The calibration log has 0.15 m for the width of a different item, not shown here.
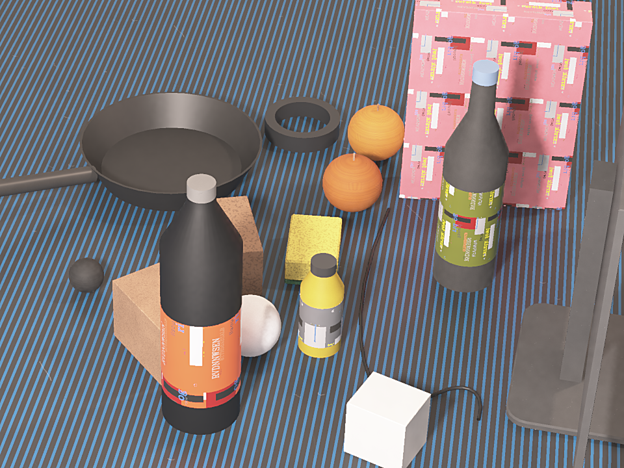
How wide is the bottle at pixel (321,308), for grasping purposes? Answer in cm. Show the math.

Depth ≈ 209.1 cm
Edge pixels: (300, 304), (343, 306)
Span in pixels = √((343 − 300)² + (306 − 304)²) = 43 px
Focal length ≈ 1820 px
True span = depth × span in pixels / focal length = 209.1 × 43 / 1820 = 4.9 cm
